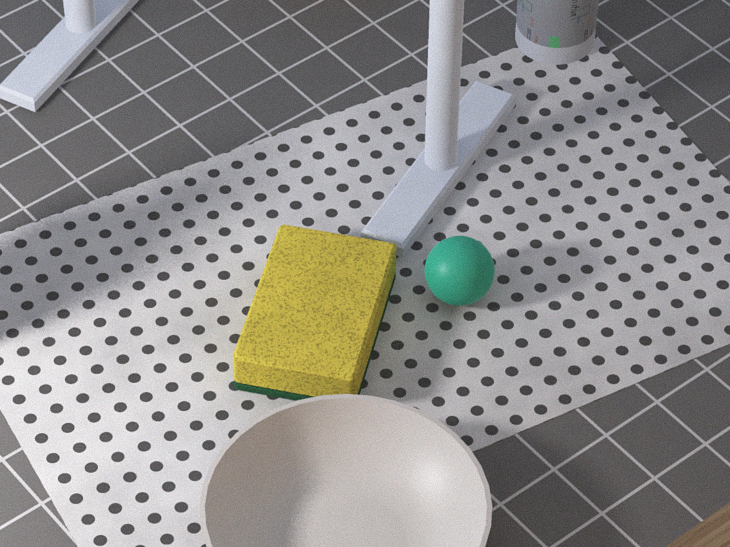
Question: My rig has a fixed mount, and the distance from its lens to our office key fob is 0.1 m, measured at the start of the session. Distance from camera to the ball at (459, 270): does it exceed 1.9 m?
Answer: no

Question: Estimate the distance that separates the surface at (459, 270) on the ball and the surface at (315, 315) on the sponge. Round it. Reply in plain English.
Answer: Estimated: 0.1 m.

